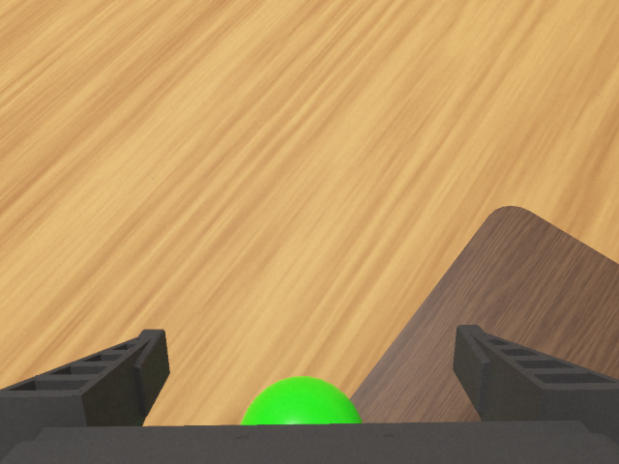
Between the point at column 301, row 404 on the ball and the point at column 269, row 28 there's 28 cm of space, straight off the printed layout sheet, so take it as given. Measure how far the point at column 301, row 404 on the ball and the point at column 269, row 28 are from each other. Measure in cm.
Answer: 28 cm.
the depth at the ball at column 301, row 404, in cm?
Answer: 16.5 cm.
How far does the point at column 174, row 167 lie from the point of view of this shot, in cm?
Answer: 27.8 cm.
